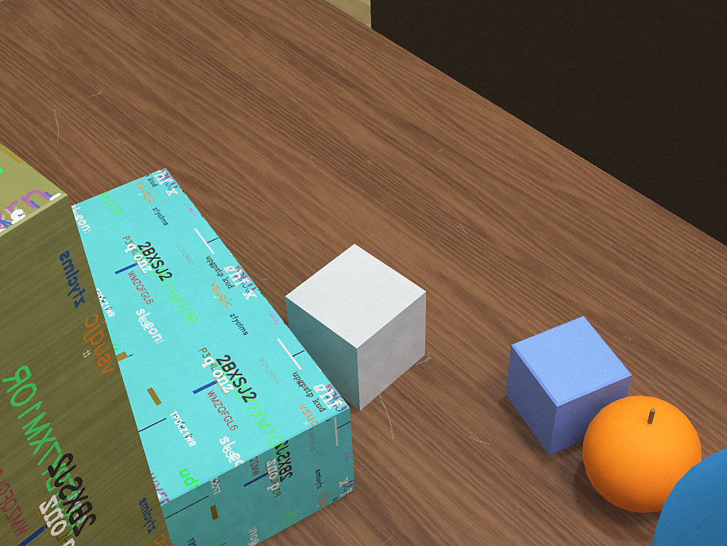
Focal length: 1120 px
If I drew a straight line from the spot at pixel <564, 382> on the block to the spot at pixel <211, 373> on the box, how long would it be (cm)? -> 18.5
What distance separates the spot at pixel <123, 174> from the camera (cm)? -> 78.8
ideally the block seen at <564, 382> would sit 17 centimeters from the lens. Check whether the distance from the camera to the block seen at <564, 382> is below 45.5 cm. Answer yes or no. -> no
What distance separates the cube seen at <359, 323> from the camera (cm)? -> 61.3
